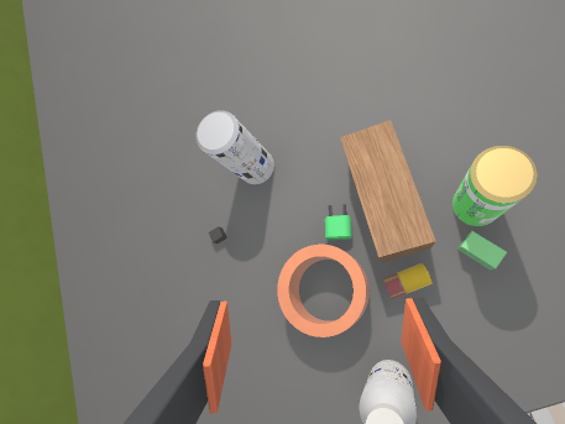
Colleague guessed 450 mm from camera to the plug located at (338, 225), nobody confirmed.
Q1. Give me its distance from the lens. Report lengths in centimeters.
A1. About 47.2 centimetres.

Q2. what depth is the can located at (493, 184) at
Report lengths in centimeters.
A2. Estimated at 32.3 centimetres.

